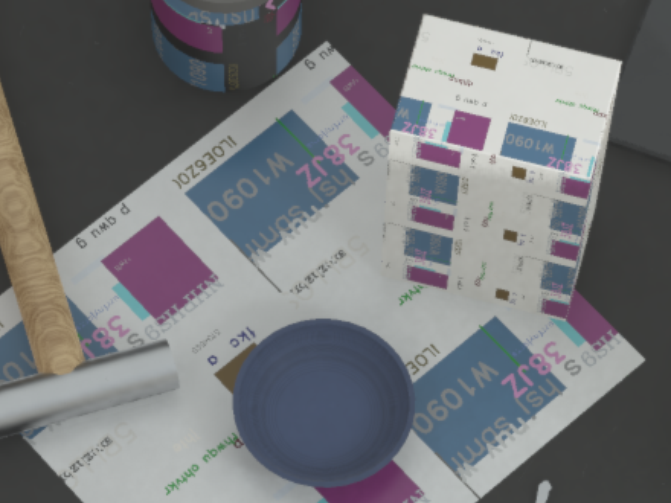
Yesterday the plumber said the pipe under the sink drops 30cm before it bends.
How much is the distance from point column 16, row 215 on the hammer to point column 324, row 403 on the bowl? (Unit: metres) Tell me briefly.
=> Straight line: 0.19 m.
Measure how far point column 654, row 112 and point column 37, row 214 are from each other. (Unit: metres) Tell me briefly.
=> Roughly 0.33 m in a straight line.
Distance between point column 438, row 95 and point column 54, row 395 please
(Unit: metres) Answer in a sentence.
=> I get 0.26 m.
